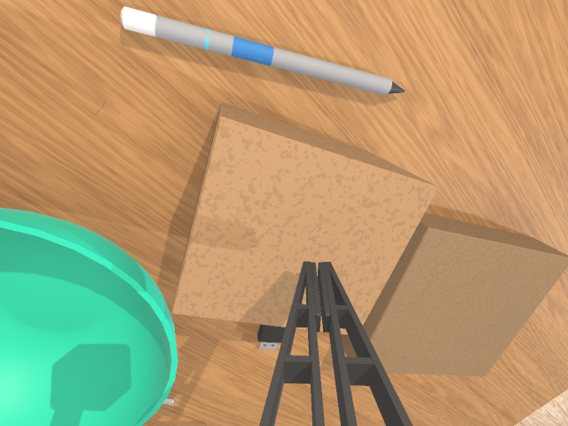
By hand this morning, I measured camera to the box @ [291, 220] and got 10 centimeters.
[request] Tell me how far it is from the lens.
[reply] 10 centimeters
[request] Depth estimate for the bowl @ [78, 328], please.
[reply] 16.6 centimeters
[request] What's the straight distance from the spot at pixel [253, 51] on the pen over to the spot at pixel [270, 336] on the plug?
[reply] 16.3 centimeters
